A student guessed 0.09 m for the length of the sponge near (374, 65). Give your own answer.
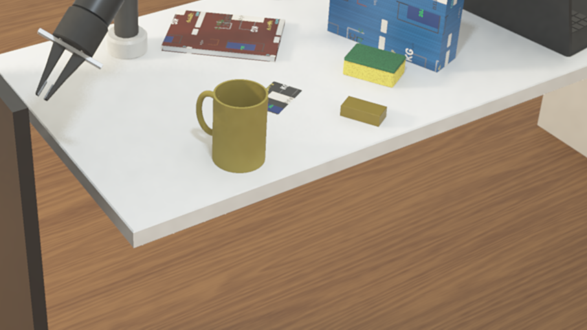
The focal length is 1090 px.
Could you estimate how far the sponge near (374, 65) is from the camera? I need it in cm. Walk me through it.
Actual span ≈ 9.9 cm
Opposite edges: (344, 57), (403, 73)
Span in pixels = √((403 - 344)² + (73 - 57)²) = 61 px
Depth = focal length × actual span / span in pixels = 1090 × 9.9 / 61 = 176.9 cm
